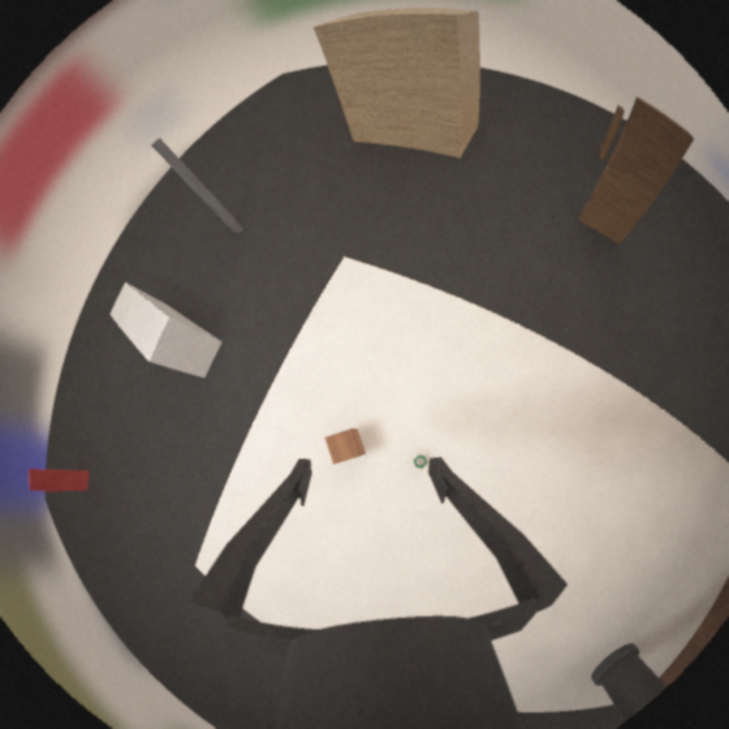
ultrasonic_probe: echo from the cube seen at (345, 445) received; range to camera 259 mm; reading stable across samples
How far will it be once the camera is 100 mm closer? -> 159 mm
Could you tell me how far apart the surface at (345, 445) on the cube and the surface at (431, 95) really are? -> 1947 mm
